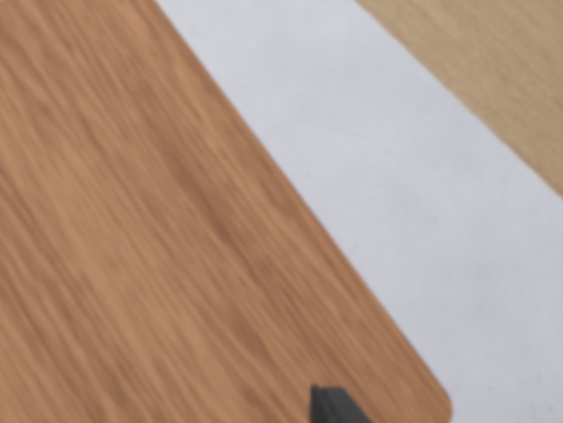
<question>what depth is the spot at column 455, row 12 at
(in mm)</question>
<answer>About 1485 millimetres.</answer>
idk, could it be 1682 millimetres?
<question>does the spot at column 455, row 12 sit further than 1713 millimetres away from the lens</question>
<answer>No.</answer>
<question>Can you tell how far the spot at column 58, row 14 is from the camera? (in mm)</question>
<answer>About 333 millimetres.</answer>
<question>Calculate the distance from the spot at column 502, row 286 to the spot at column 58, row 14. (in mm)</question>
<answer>About 298 millimetres.</answer>
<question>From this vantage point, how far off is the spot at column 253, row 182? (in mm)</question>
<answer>About 341 millimetres.</answer>
